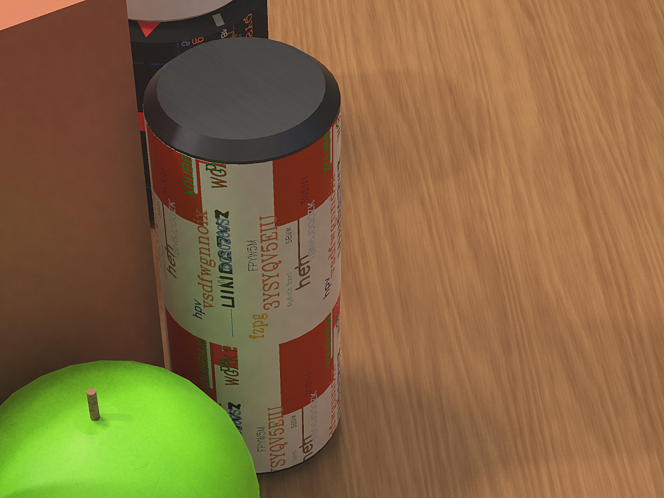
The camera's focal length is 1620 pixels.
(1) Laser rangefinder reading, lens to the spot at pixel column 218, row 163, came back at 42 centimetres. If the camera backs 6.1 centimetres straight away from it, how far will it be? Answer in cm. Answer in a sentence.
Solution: That comes to 48.1 centimetres.
